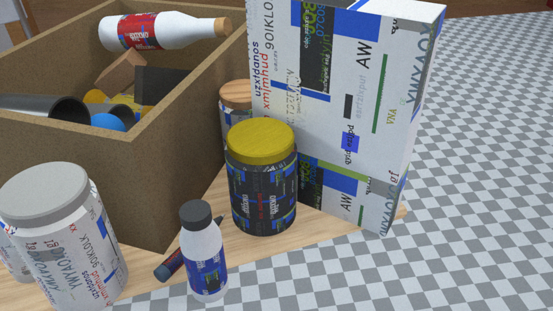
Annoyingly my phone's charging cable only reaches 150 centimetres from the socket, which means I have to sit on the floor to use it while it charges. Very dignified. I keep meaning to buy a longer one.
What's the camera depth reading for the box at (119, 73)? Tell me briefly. 65.4 centimetres from the camera.
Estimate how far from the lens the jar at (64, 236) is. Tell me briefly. Close to 36 centimetres.
